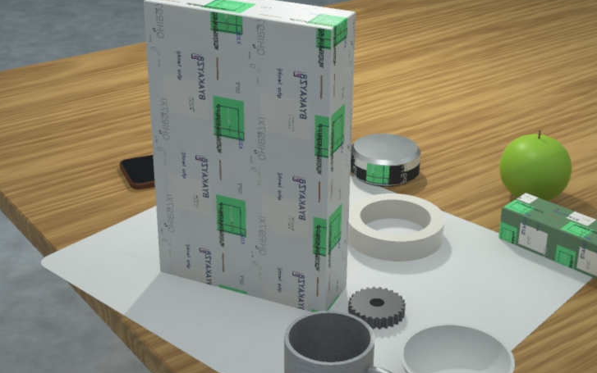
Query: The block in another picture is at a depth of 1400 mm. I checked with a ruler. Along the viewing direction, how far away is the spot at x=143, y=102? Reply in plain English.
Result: Close to 1369 mm.
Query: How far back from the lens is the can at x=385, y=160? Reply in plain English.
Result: 1125 mm from the camera.
